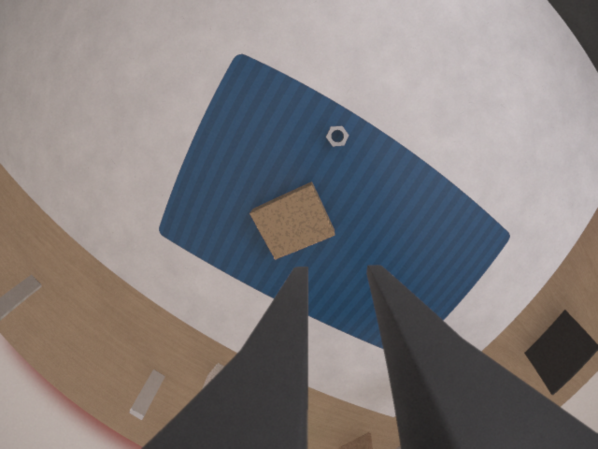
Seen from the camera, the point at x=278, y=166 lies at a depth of 38.1 cm.
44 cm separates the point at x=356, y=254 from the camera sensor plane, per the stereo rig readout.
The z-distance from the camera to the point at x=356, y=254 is 44 cm.
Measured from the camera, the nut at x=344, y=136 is 36.4 cm away.
